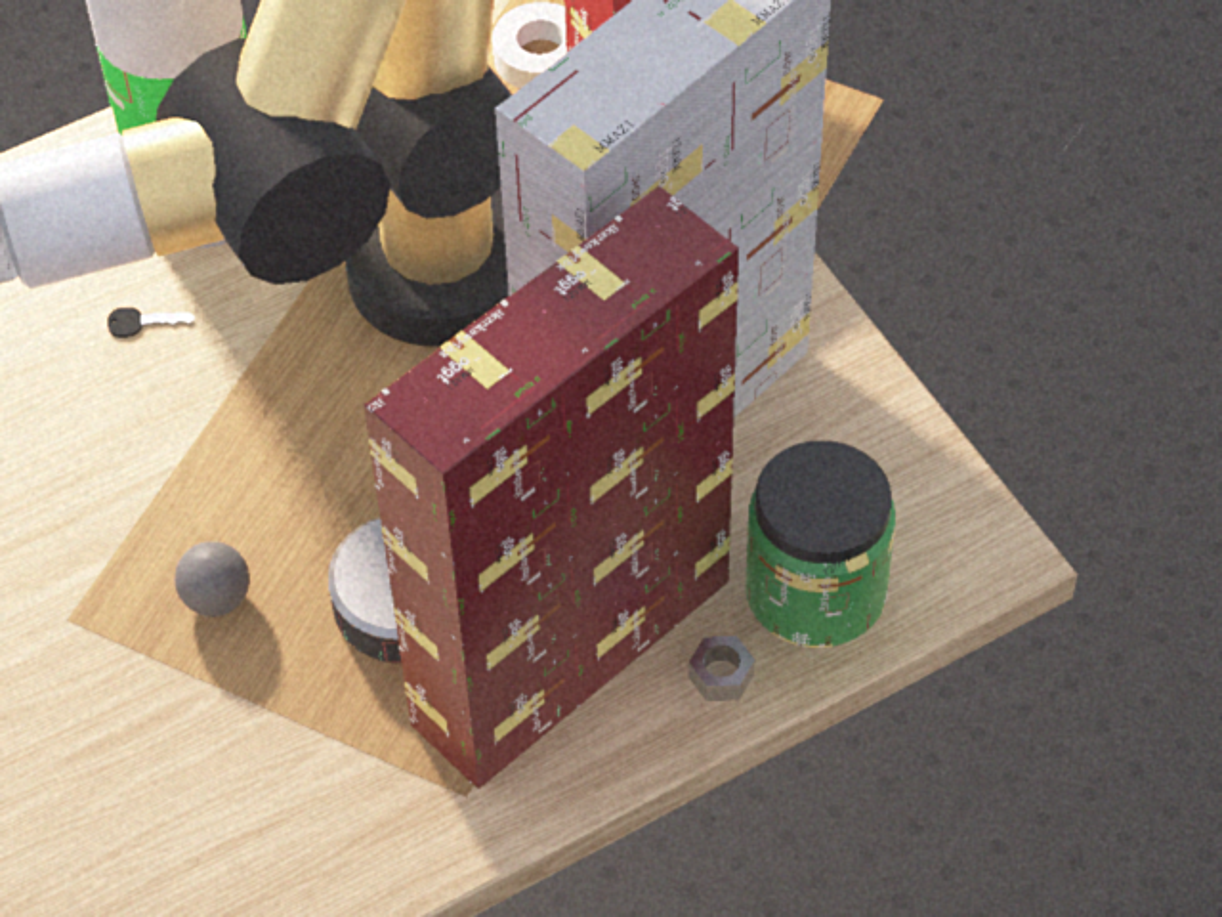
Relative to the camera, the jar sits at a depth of 1.53 m.
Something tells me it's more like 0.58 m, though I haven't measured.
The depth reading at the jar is 1.53 m.
